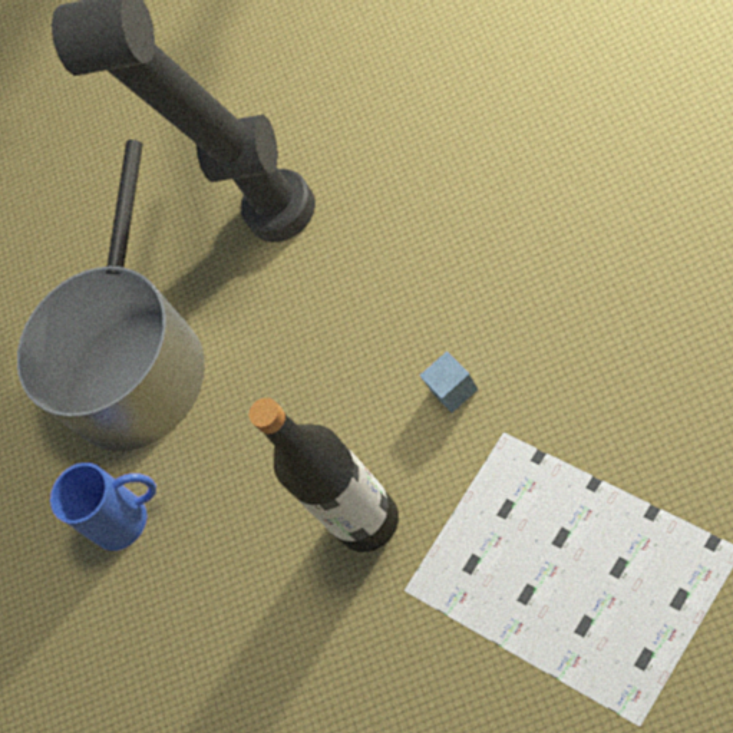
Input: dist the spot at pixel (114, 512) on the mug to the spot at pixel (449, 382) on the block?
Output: 42 cm
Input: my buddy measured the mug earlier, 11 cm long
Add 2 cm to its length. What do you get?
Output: 13 cm
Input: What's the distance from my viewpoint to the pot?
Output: 176 cm
